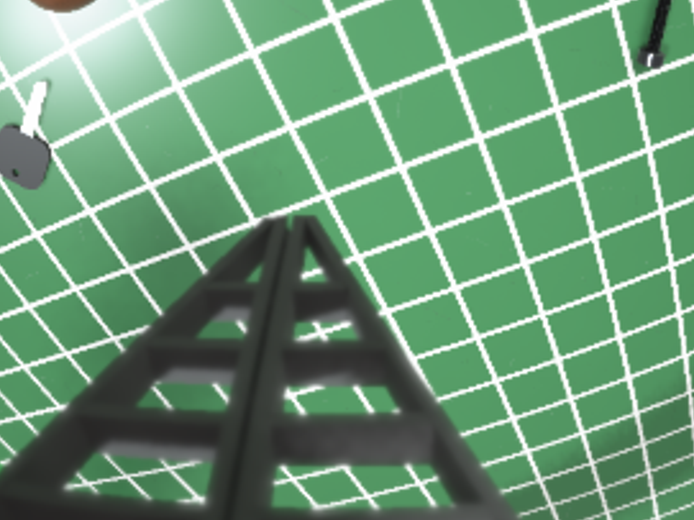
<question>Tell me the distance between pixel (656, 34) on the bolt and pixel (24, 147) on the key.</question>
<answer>0.275 m</answer>
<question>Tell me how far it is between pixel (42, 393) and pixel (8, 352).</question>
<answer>0.034 m</answer>
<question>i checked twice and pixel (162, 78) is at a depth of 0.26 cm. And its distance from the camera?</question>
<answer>Roughly 0.258 m. The 0.26 cm figure must have the wrong number or unit.</answer>
